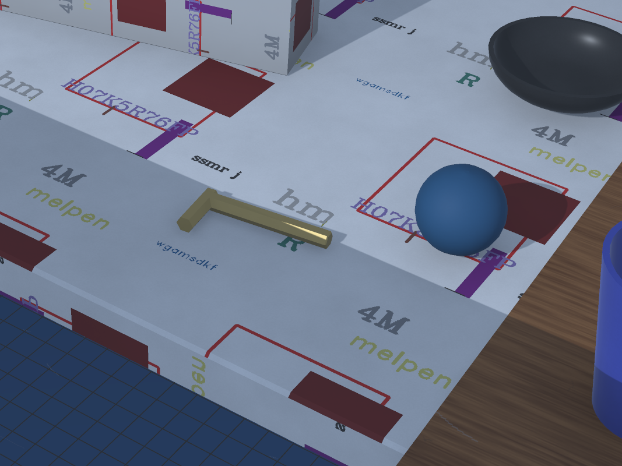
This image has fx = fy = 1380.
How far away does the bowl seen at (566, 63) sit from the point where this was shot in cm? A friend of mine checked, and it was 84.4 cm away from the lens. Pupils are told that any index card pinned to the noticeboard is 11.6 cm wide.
84.4 cm
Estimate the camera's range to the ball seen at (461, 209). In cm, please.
66.4 cm
